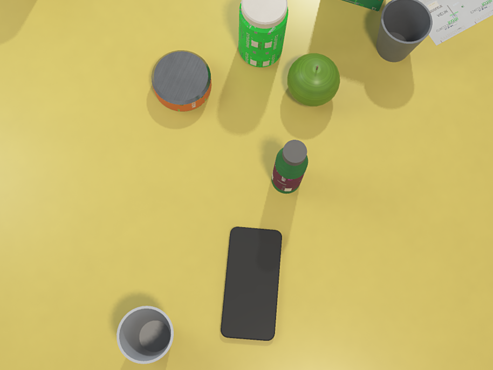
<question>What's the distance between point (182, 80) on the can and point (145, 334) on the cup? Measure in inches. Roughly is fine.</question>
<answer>14 inches</answer>
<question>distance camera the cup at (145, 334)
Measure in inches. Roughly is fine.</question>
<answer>32 inches</answer>
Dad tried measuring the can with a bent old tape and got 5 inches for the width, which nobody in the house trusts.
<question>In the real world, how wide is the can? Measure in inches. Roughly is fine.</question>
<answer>3 inches</answer>
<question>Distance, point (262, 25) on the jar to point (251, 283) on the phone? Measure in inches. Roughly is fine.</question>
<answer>14 inches</answer>
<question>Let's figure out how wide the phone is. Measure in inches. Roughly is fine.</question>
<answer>3 inches</answer>
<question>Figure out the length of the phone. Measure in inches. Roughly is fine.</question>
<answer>6 inches</answer>
